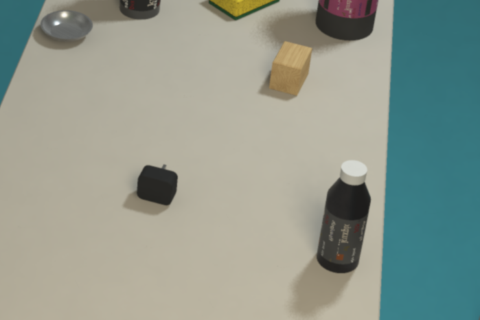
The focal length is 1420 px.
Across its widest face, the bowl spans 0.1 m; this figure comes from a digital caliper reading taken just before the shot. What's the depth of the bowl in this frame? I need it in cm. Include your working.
True size = 10.0 cm (given)
Opposite edges: (40, 26), (92, 26)
Apparent size = 92 - 40 = 52 px
Depth = focal length · true size / apparent size = 1420 · 10.0 / 52 = 273.1 cm
